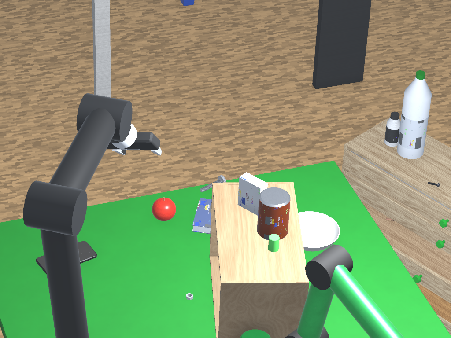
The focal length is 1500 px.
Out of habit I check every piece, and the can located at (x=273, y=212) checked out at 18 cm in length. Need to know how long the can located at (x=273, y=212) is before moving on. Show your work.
Real size ≈ 18.0 cm (from the question)
So the length is 18.0 cm.
